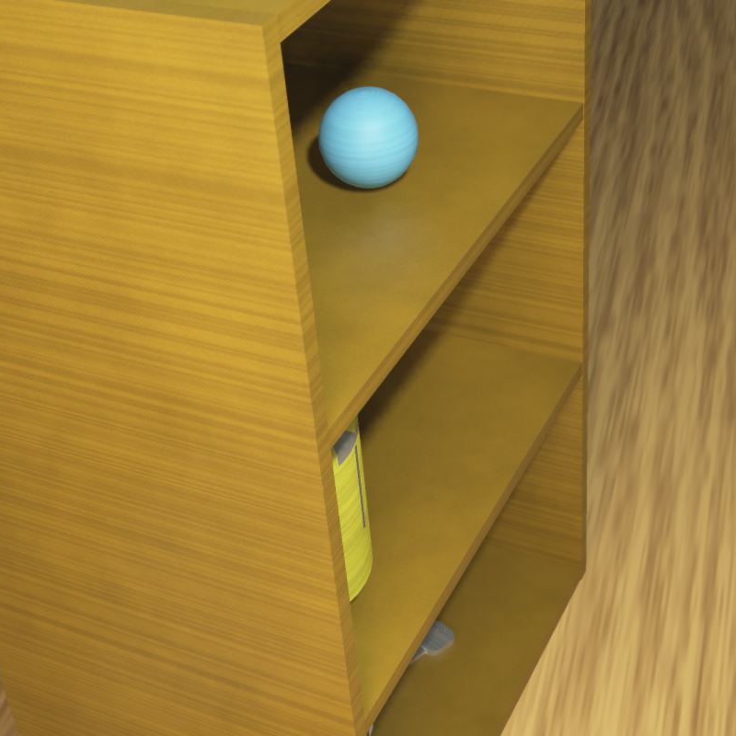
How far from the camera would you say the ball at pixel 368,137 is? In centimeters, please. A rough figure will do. ~56 cm
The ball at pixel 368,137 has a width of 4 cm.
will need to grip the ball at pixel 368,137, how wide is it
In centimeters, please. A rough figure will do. 4 cm
